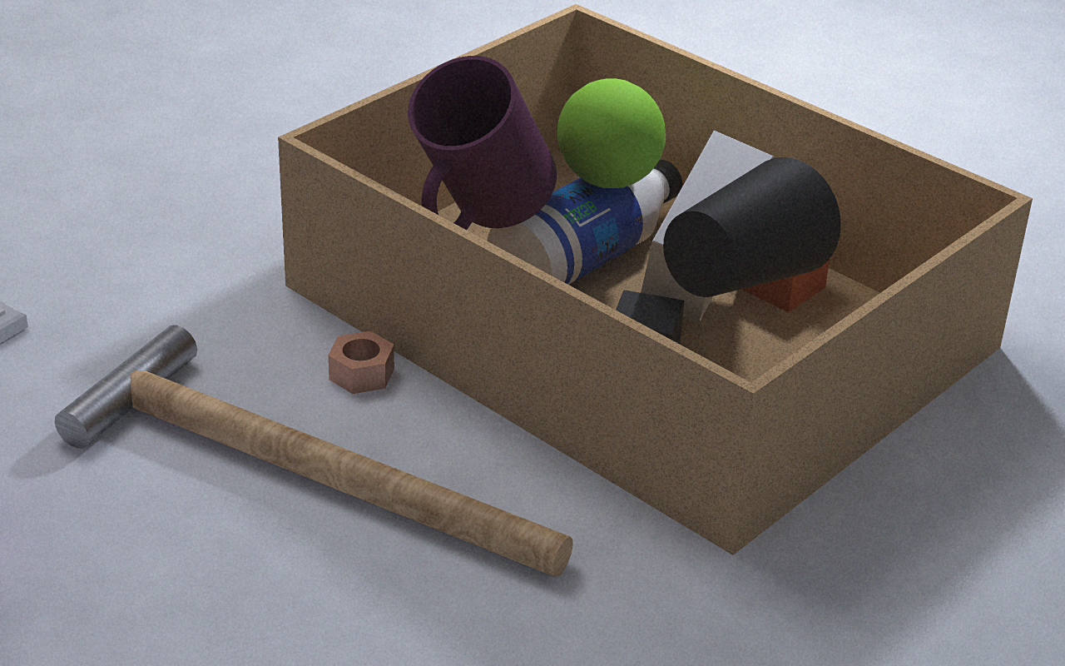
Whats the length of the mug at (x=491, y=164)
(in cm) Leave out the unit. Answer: 11.9
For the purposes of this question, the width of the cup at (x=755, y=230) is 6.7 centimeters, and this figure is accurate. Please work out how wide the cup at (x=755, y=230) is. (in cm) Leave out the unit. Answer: 6.7
